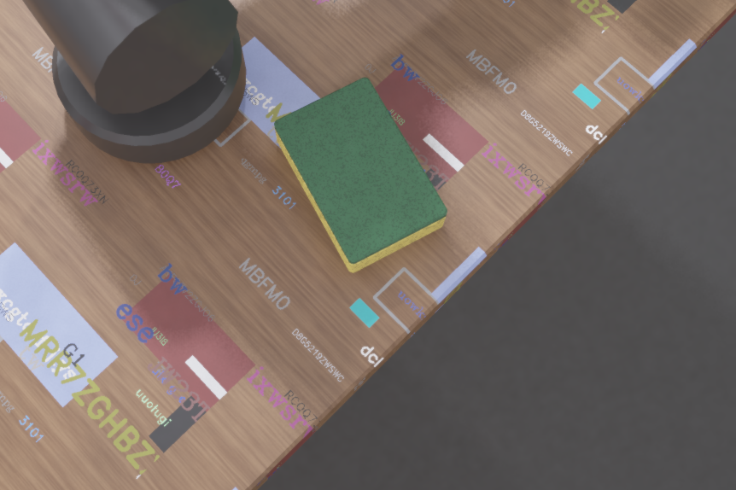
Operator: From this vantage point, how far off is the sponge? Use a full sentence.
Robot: The camera is separated from the sponge by 52.1 centimeters.
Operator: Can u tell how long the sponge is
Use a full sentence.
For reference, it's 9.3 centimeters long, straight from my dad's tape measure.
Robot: Along its longest axis, the sponge measures 9.3 centimeters.
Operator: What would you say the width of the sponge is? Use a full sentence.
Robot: Width-wise, the sponge comes in at 6.1 centimeters.
